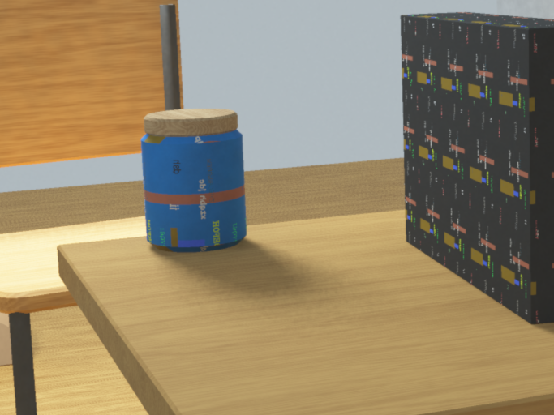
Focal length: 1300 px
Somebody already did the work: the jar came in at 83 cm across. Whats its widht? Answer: I think there's been a mix-up: it looks like 83mm, not 83 cm.
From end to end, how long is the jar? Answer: 122mm.
